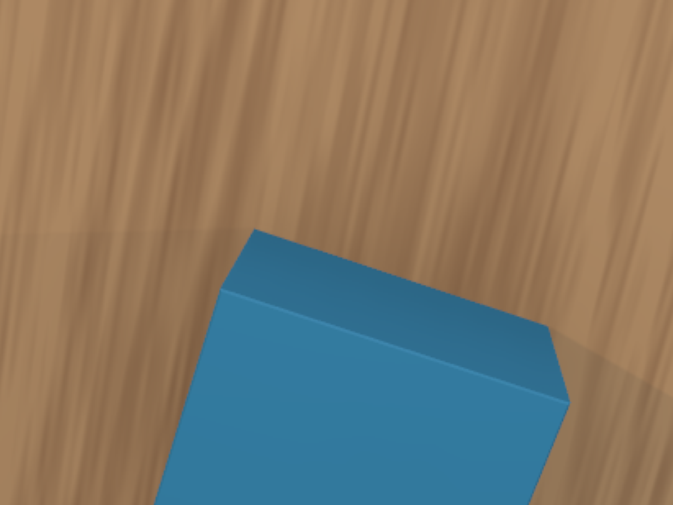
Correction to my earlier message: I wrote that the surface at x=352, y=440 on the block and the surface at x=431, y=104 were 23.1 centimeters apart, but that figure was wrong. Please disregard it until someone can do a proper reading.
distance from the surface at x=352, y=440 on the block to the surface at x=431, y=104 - 6.2 centimeters
